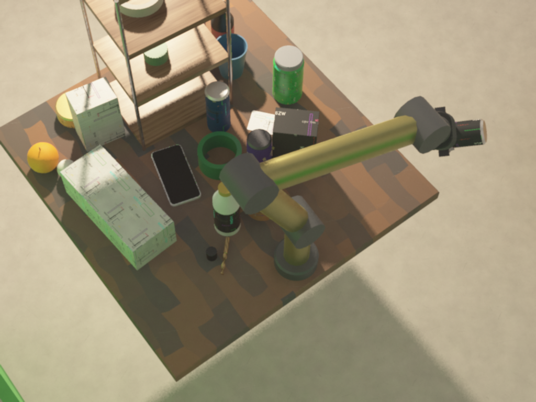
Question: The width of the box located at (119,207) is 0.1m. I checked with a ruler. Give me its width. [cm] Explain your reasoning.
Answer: True span ≈ 10.0 cm, as given
Answer: 10.0 cm
